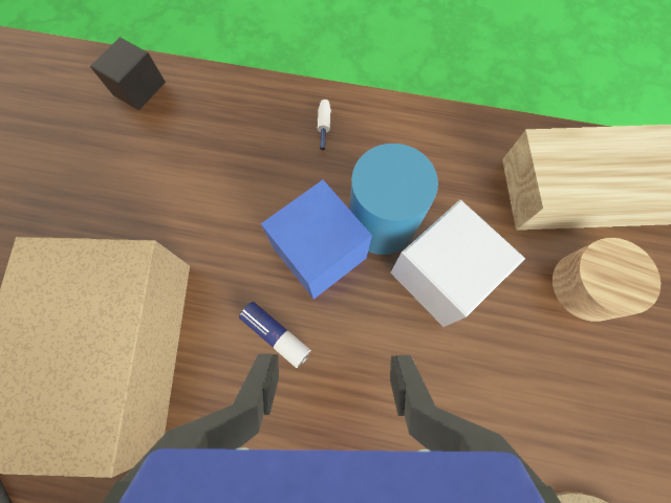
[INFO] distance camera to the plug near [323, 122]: 0.29 m.
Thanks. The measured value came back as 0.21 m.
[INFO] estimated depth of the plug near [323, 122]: 0.21 m.
